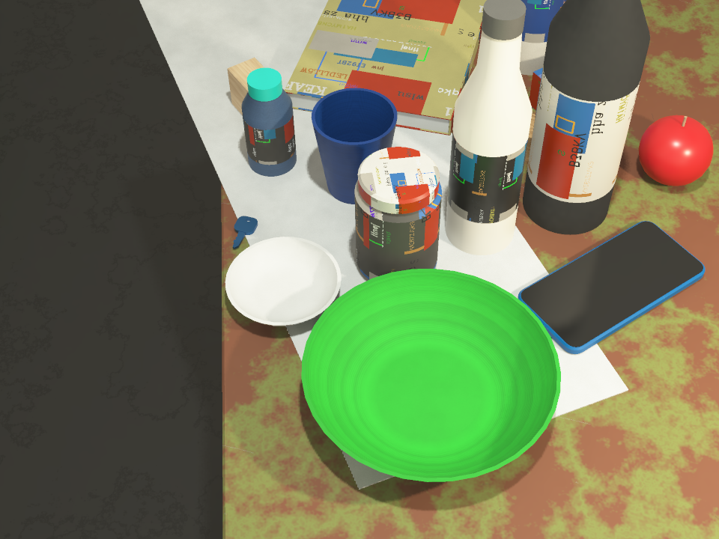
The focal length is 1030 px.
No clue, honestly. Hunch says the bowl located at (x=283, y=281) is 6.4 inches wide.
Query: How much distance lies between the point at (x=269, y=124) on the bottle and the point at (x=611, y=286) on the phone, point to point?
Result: about 12.8 inches
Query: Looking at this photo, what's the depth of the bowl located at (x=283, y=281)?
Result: about 33.9 inches
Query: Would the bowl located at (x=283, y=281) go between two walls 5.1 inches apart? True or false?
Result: true
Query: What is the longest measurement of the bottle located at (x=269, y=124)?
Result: about 4 inches
